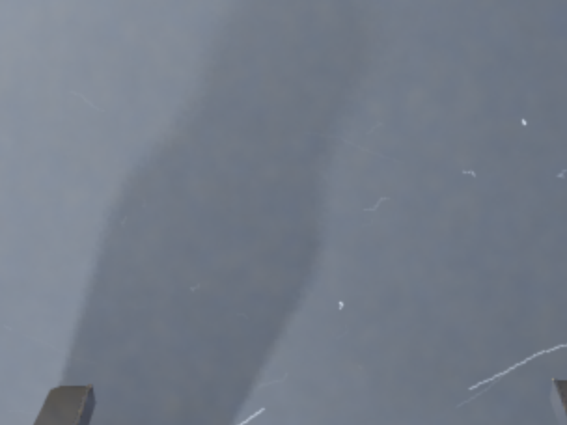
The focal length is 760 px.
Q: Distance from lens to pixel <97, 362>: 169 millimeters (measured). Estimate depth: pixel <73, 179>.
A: 144 millimeters
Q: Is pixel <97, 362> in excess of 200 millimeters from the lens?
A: no
